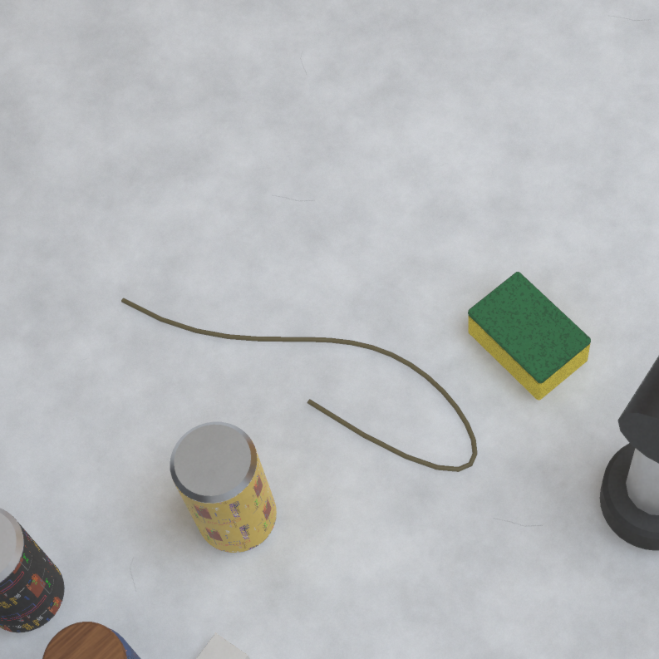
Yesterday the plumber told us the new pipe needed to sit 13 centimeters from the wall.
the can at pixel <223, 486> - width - 6.4 centimeters
